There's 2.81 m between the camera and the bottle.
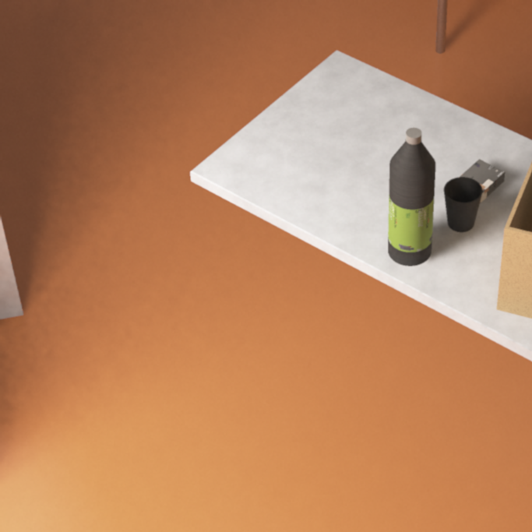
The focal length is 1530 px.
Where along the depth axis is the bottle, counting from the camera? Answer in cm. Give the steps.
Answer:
Depth = 281.0 cm (given)
Answer: 281.0 cm
